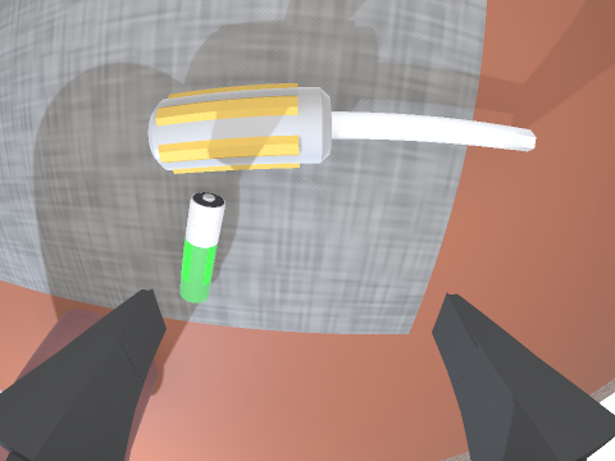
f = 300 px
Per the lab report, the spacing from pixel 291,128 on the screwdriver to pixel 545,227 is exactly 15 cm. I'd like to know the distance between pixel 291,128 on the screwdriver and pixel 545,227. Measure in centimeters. 15 cm
